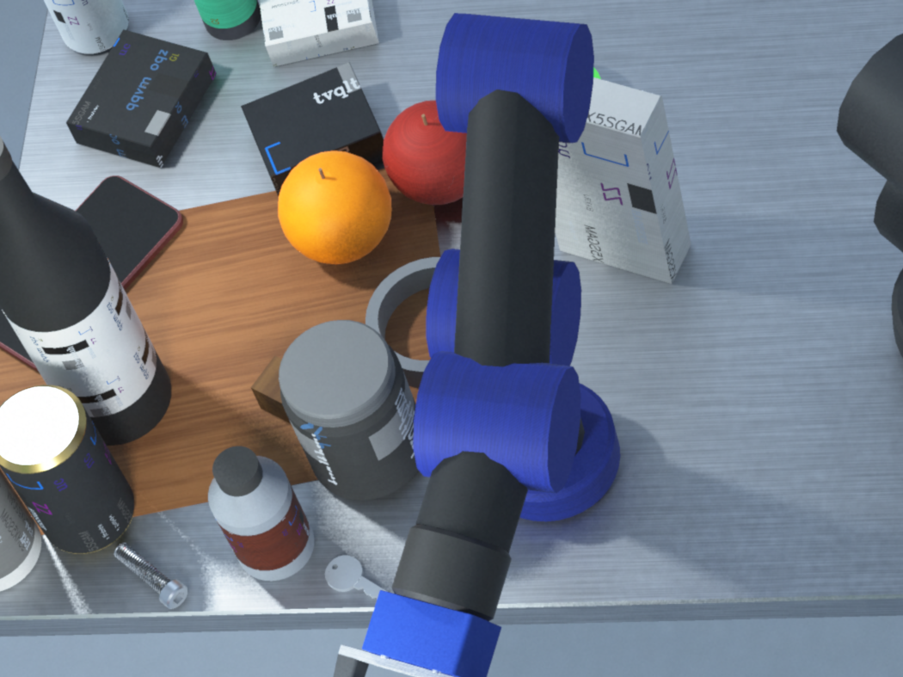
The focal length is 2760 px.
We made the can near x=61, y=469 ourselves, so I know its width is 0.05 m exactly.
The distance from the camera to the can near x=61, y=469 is 1.39 m.
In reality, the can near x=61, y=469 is 0.05 m wide.
